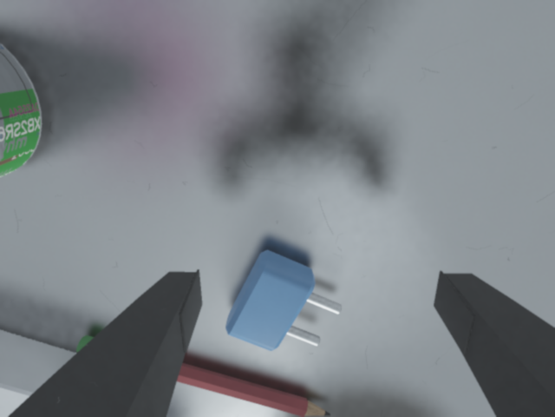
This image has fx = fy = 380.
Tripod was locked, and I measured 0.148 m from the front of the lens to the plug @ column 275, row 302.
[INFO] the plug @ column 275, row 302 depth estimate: 0.148 m
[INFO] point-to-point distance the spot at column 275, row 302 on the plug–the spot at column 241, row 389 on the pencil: 0.058 m
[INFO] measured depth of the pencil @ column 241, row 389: 0.177 m
